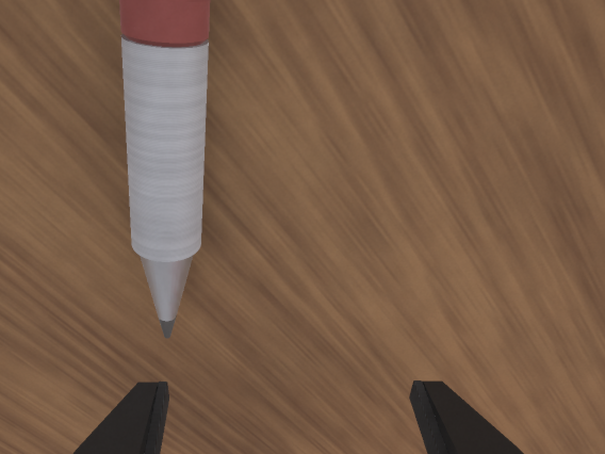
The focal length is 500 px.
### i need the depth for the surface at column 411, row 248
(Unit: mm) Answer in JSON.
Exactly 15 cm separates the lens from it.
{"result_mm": 150}

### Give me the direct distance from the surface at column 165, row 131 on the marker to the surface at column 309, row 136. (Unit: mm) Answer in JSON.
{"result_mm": 39}

